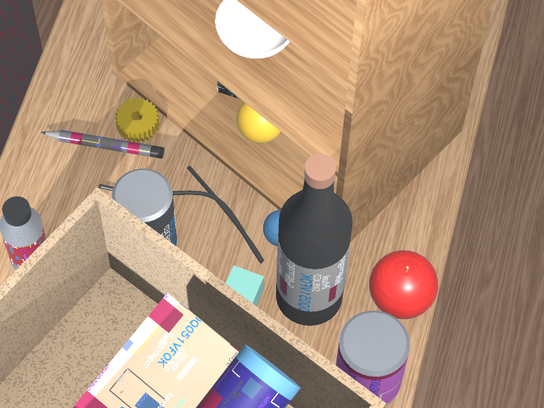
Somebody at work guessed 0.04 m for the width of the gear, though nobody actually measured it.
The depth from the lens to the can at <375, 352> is 1.6 m.
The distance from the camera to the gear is 1.84 m.
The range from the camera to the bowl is 1.68 m.
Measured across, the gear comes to 0.05 m.
